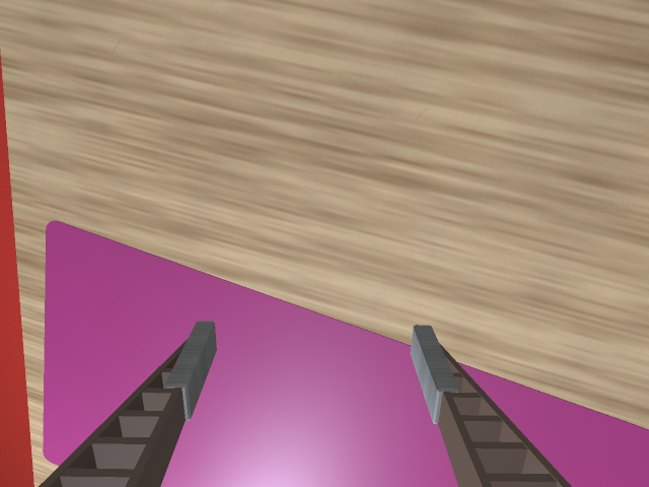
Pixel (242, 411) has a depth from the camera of 273 millimetres.
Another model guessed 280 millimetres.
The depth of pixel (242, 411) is 273 millimetres.
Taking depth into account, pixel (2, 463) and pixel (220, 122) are 2306 millimetres apart.
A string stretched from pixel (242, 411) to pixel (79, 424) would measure 131 millimetres.
